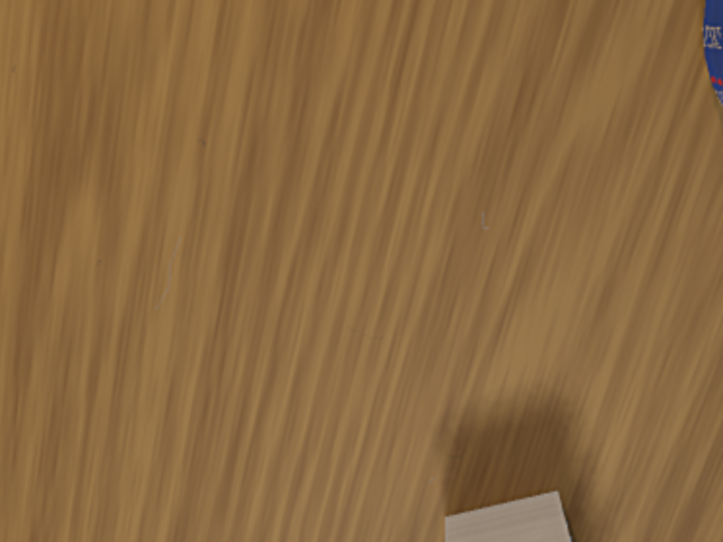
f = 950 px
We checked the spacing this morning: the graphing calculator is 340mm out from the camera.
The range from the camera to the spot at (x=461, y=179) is 257mm.
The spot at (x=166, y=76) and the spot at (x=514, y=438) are 139mm apart.
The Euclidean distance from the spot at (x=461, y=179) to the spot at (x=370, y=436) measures 80mm.
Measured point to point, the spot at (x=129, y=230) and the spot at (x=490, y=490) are 129mm apart.
